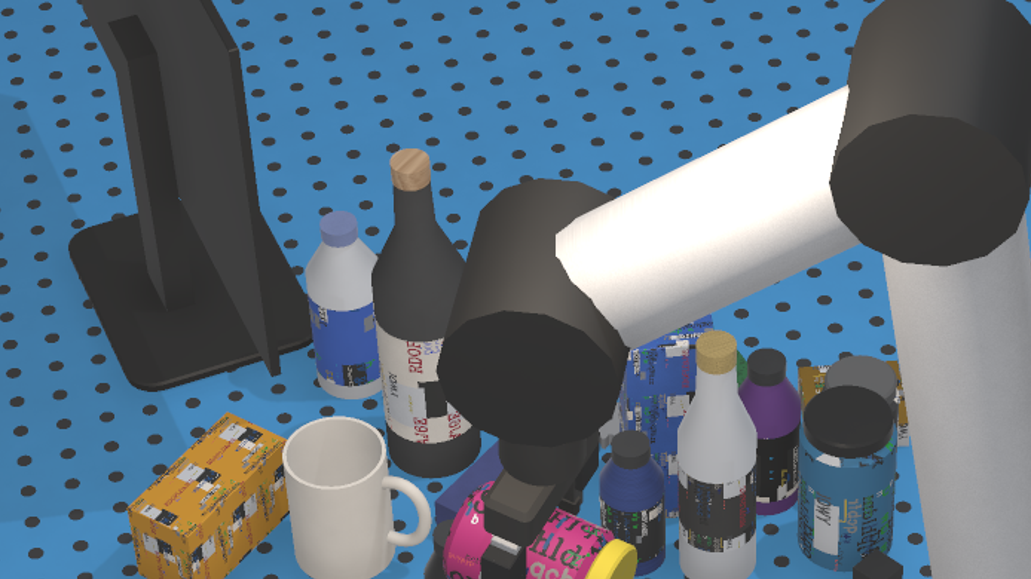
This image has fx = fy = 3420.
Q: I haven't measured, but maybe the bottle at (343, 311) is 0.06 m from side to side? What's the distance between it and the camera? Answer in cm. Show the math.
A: Real size ≈ 5.3 cm
Edges: (309, 306), (372, 304)
Size in the image = √((372 - 309)² + (306 - 304)²) = 63 px
Depth = focal length · real size / size in the image = 3420 · 5.3 / 63 = 287.7 cm
